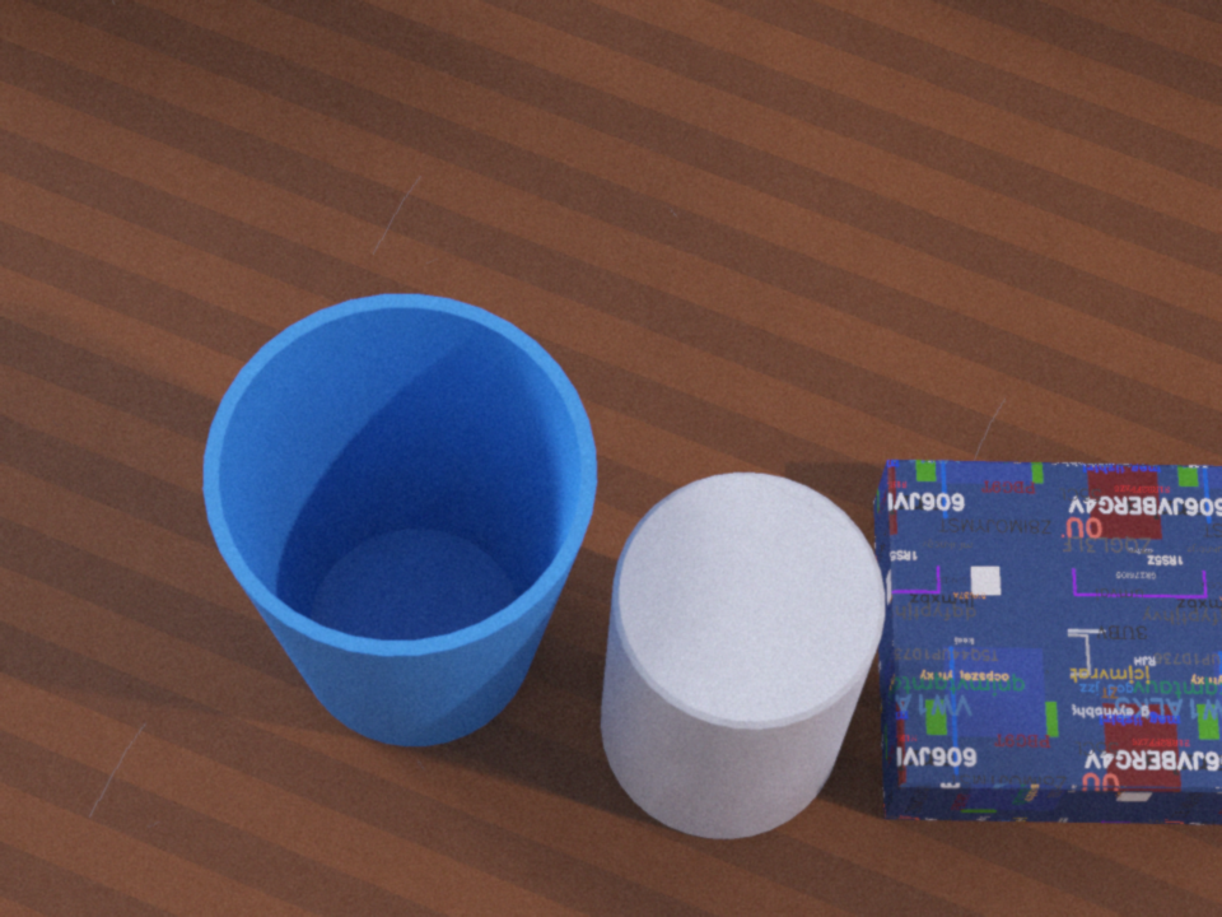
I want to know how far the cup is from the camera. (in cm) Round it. about 62 cm
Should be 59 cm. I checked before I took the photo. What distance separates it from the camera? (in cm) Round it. 59 cm
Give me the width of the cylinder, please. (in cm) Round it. about 5 cm
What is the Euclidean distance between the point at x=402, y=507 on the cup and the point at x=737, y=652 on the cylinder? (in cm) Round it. about 11 cm
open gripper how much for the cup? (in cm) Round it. about 7 cm
